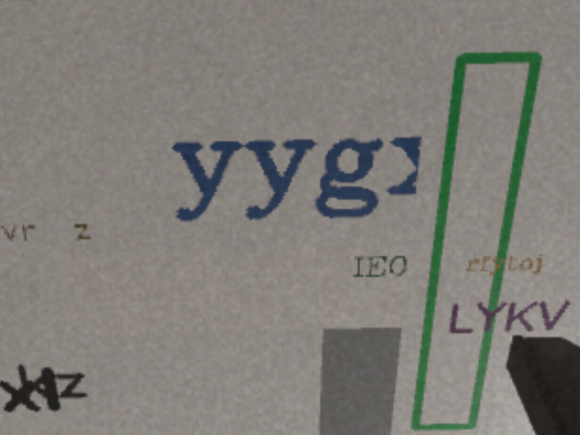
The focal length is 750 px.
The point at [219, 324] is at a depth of 5.7 in.
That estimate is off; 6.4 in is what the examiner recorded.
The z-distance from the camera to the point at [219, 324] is 6.4 in.
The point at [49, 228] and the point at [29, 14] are 1.7 in apart.
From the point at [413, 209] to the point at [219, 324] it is 1.9 in.
